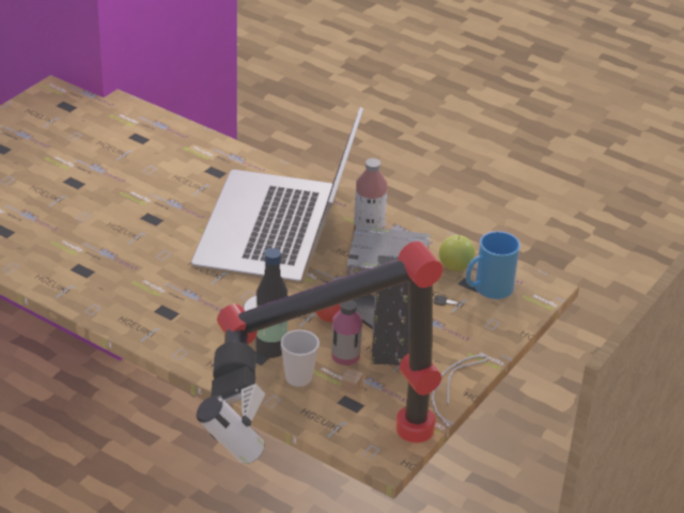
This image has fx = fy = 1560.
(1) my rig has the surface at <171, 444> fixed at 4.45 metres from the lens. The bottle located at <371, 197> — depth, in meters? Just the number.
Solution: 3.63
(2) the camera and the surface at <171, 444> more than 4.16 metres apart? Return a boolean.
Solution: true
